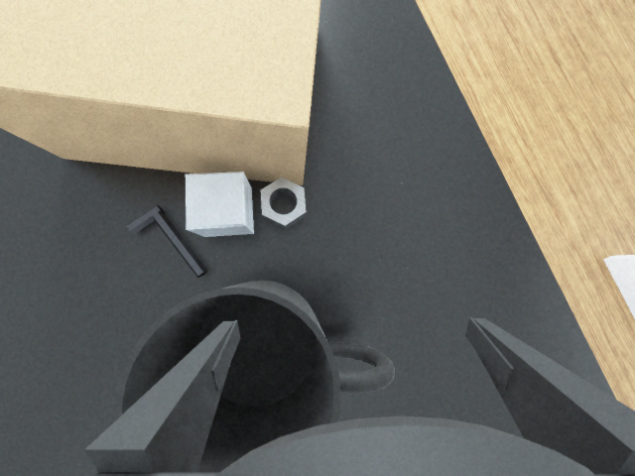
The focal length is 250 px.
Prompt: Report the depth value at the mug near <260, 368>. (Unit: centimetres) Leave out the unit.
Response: 18.2

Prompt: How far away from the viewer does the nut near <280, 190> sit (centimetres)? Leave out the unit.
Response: 19.4

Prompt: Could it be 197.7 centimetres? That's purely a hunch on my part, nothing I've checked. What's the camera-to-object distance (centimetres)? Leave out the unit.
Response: 19.4

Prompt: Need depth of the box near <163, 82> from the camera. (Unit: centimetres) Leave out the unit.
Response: 12

